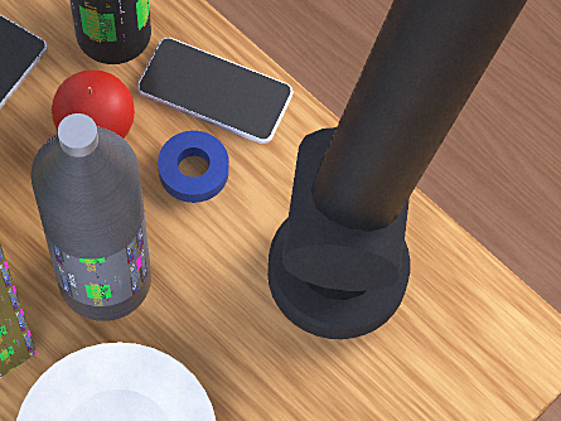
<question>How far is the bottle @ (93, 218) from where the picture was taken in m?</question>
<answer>1.32 meters.</answer>
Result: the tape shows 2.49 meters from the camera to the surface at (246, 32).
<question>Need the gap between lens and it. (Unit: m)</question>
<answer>2.49 meters.</answer>
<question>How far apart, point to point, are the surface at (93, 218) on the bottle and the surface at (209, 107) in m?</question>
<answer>0.3 meters.</answer>
